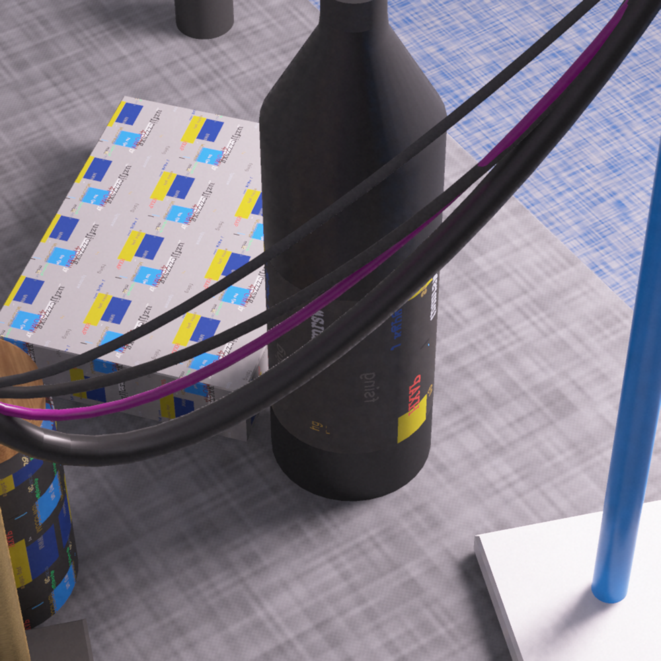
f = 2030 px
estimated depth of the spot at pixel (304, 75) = 91.2 centimeters
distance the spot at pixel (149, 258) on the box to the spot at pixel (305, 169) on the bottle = 25.4 centimeters
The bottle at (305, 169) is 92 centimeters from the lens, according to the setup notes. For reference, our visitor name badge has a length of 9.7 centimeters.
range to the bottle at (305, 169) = 92 centimeters
